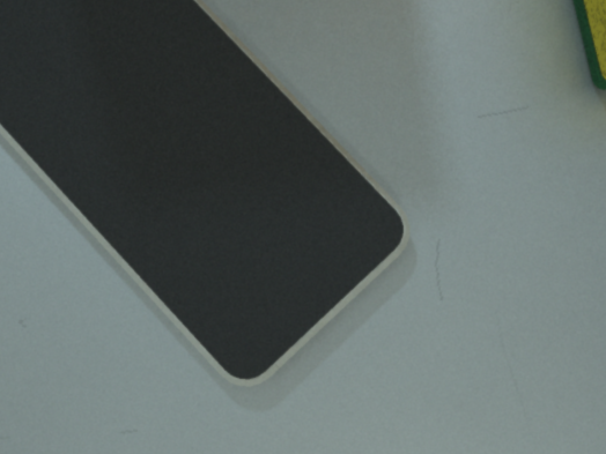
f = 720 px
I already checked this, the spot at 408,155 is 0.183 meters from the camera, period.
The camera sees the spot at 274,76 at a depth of 0.181 meters.
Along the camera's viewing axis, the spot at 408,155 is 0.183 meters out.
